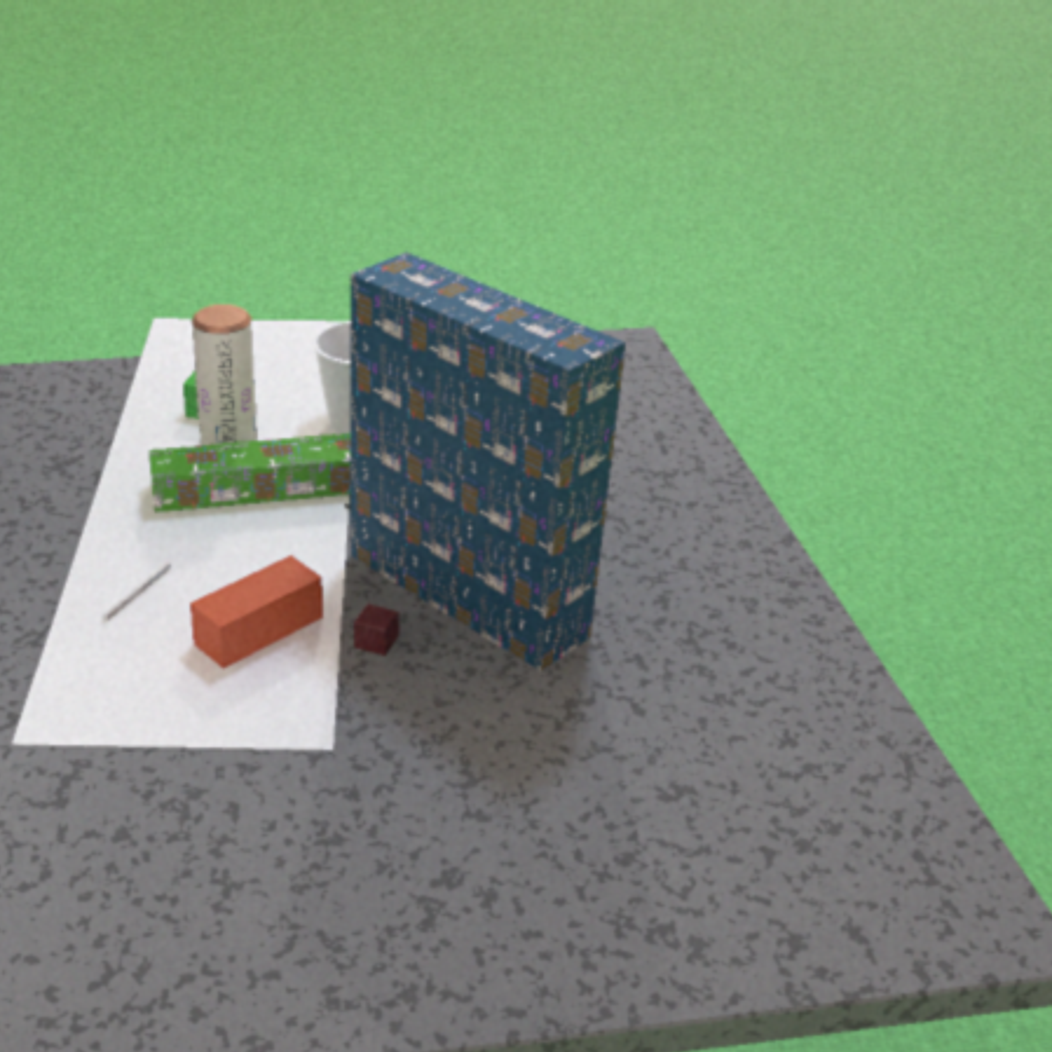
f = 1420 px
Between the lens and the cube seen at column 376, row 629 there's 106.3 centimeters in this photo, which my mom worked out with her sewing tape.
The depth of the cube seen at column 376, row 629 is 106.3 centimeters.
